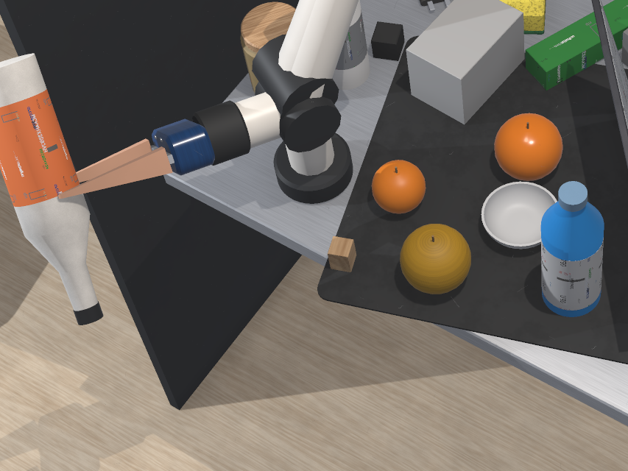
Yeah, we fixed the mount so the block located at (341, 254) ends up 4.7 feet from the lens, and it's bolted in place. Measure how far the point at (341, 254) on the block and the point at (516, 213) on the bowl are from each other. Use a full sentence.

The straight-line distance between the point at (341, 254) on the block and the point at (516, 213) on the bowl is 0.6 feet.

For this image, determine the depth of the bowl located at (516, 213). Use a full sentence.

Relative to the camera, the bowl located at (516, 213) sits at a depth of 4.8 feet.

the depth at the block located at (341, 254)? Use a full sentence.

The z-distance from the camera to the block located at (341, 254) is 4.7 feet.

